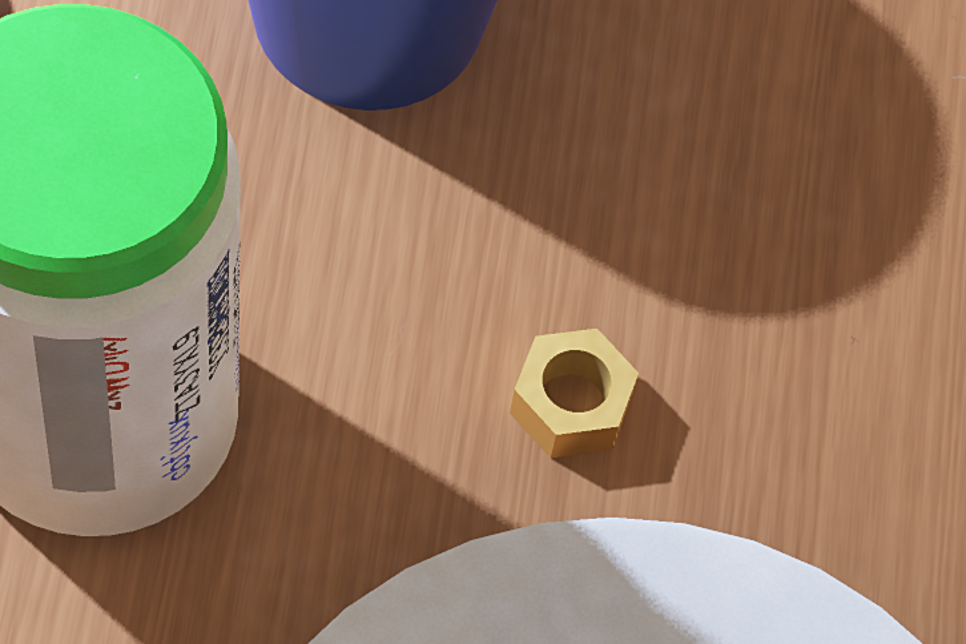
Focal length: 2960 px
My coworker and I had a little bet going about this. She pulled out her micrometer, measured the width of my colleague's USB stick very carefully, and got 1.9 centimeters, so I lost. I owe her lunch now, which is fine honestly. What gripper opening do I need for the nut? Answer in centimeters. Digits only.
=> 2.6
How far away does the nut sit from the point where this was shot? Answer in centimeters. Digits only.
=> 69.8
